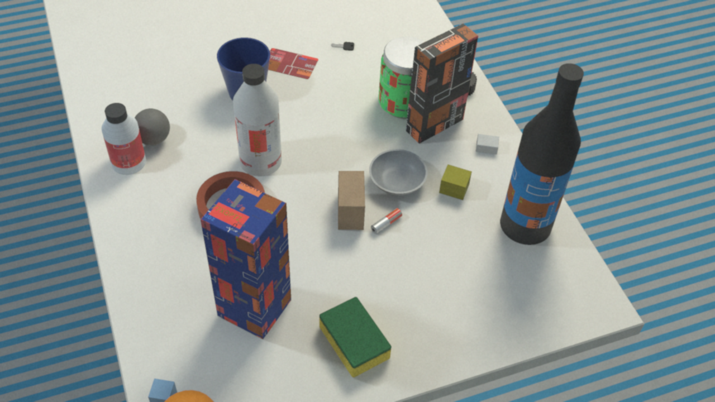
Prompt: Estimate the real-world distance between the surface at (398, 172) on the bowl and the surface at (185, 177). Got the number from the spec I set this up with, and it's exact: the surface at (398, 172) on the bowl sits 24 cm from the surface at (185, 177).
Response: 24 cm.

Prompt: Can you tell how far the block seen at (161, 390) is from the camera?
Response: 79 cm.

